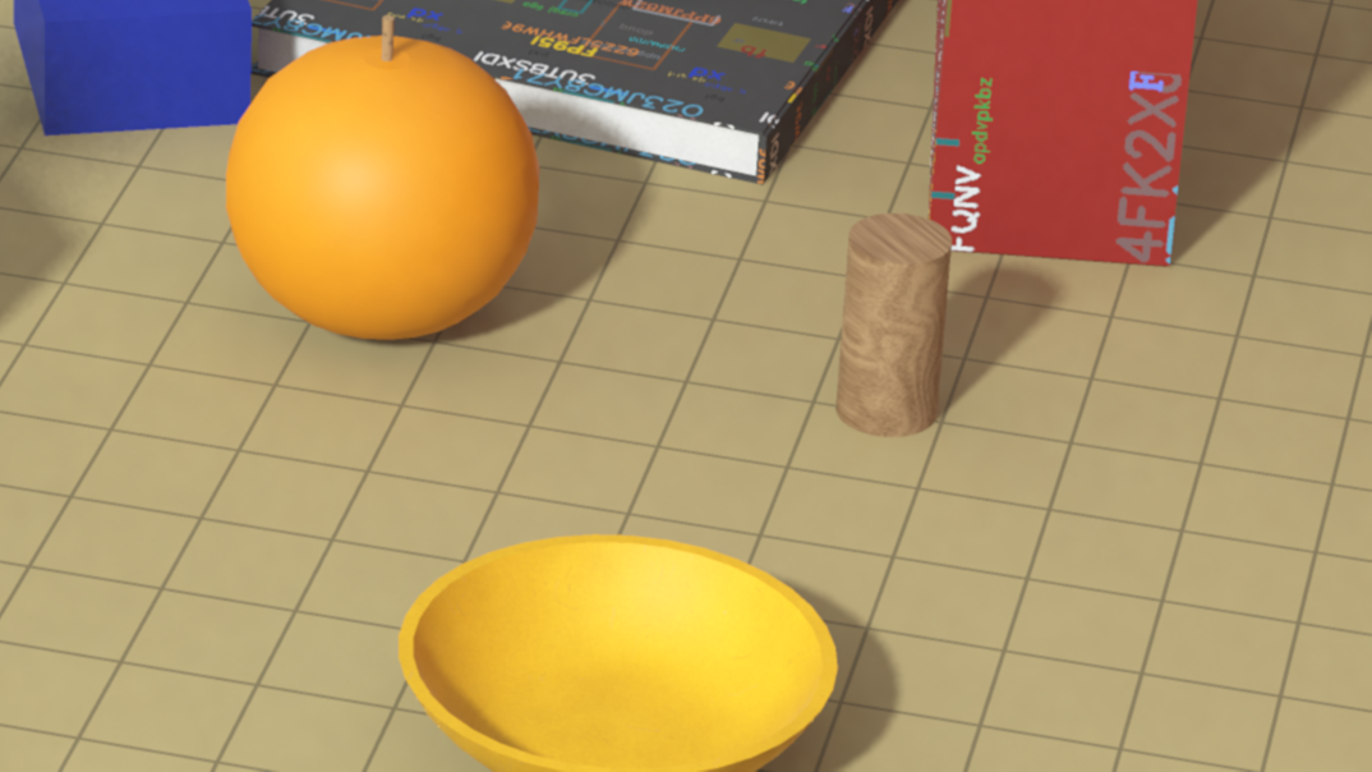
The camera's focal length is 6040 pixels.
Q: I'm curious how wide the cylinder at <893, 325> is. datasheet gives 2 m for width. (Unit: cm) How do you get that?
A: 2 m can't be right, so I'll go by the picture.
Depth: about 131.7 cm
Edges: (842, 321), (942, 328)
Size in the image = sqrt((942 - 842)^2 + (328 - 321)^2) = 100 px
Real size = depth * size in the image / focal length = 131.7 * 100 / 6040 = 2.2 cm
